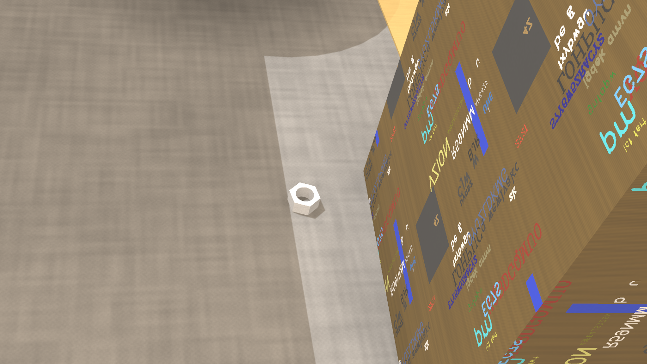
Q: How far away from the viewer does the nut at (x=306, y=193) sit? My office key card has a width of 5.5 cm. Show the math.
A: Actual size ≈ 1.4 cm
Edges: (288, 195), (319, 202)
Apparent size = √((319 - 288)² + (202 - 195)²) = 32 px
Focal length ≈ 730 px
Depth = focal length · actual size / apparent size = 730 · 1.4 / 32 = 31.9 cm
